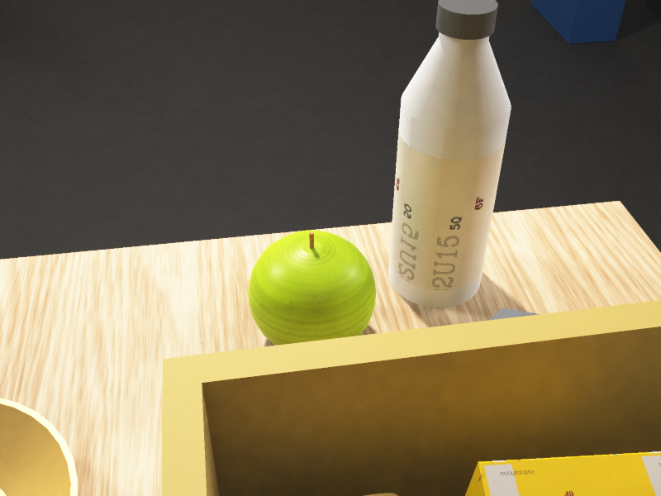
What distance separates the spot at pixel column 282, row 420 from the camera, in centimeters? 28.9
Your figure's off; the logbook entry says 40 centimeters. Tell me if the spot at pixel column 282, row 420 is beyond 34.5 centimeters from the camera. Yes.
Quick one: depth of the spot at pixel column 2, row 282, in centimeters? 67.6
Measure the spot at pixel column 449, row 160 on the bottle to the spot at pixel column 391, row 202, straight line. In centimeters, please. 168.1
